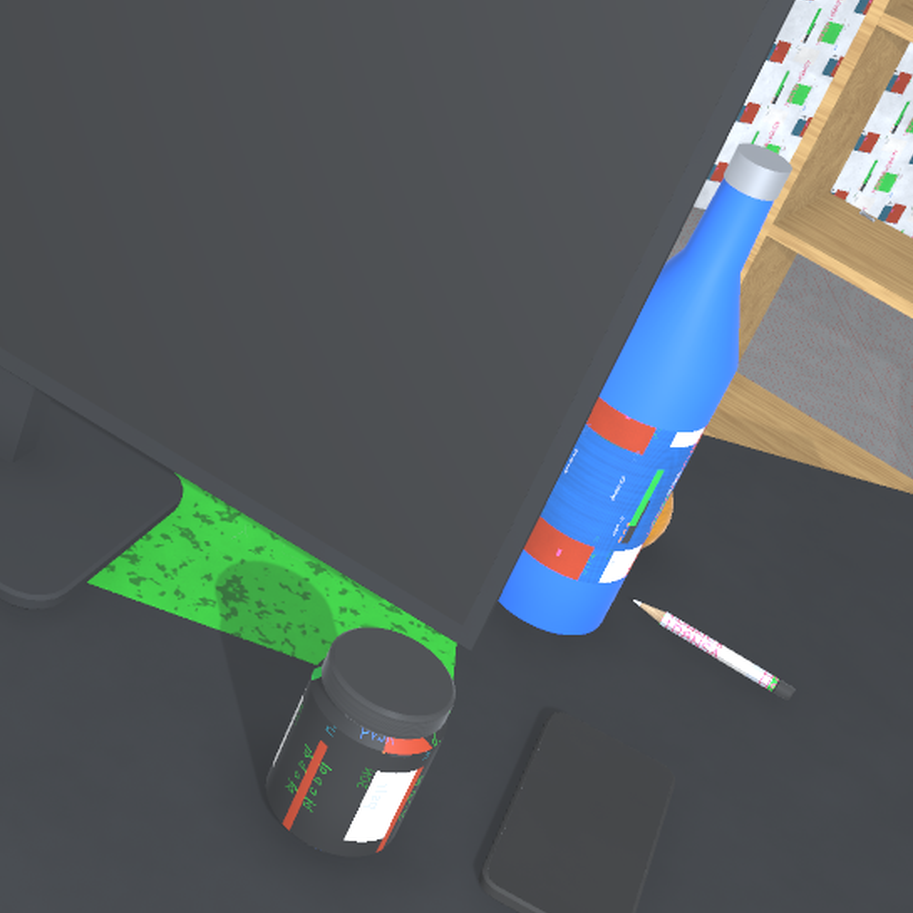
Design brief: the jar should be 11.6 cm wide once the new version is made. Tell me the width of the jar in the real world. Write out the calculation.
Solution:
Depth ~ 87.9 cm
Endpoints: (298, 710), (425, 774)
Apparent span = sqrt((425 - 298)**2 + (774 - 710)**2) = 142 px
Focal length ~ 1900 px
True span = depth * apparent span / focal length = 87.9 * 142 / 1900 = 6.6 cm
